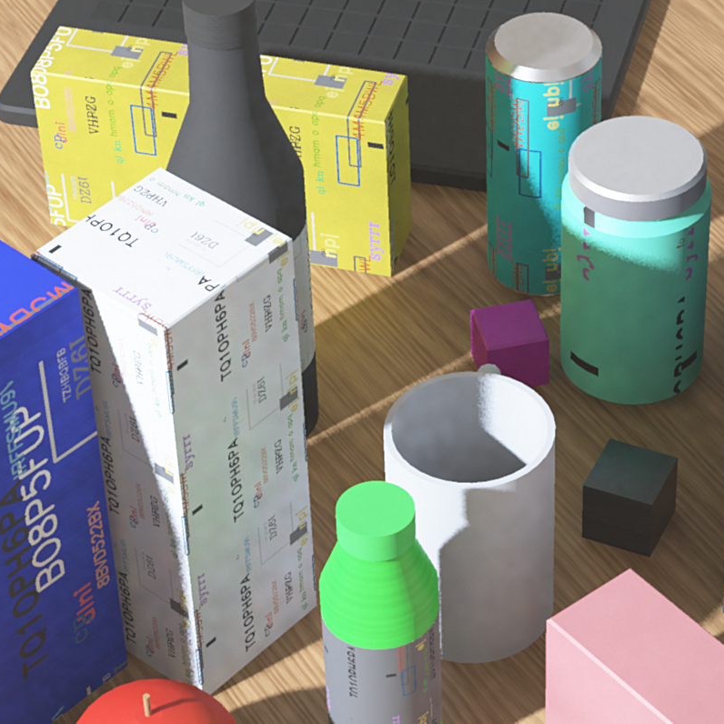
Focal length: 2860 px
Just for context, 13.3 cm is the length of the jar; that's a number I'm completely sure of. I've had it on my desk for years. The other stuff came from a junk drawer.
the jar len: 13.3 cm
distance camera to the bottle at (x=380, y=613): 108.8 cm
